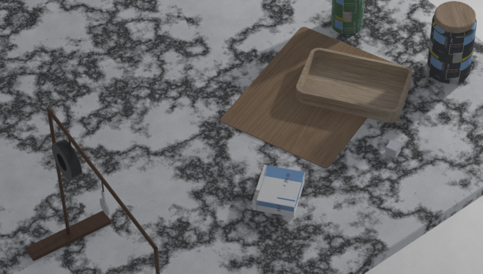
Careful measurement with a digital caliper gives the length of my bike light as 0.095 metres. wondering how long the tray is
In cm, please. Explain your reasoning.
Distance: about 281.1 cm
Endpoints: (301, 73), (406, 96)
Size in pixels = sqrt((406 - 301)^2 + (96 - 73)^2) = 107 px
Focal length: about 1430 px
Physical size = distance * size in pixels / focal length = 281.1 * 107 / 1430 = 21.0 cm
